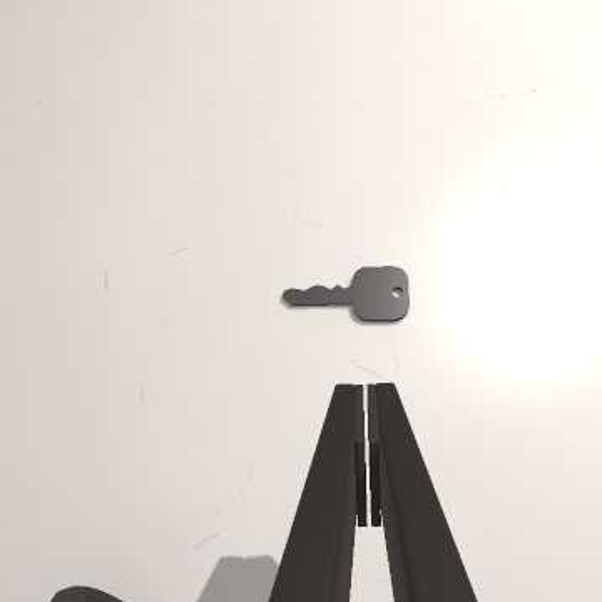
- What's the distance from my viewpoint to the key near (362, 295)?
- It's 20.2 centimetres away.
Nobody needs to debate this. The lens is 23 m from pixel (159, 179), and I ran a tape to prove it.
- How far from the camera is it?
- I think there's been a mix-up: it looks like 23 centimetres, not 23 m.
